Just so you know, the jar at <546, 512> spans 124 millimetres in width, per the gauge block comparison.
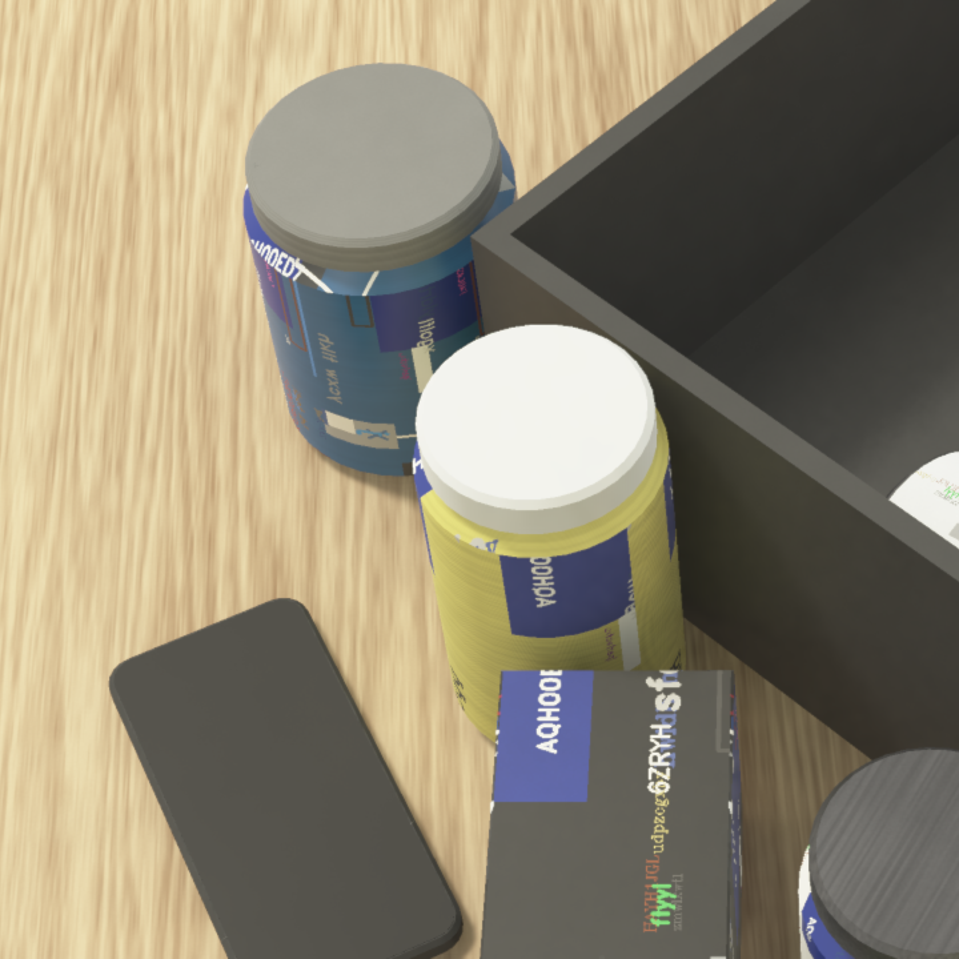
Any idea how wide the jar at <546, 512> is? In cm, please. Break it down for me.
Actual span = 12.4 cm (as stated)
There's nothing to calculate: the width is 12.4 cm.
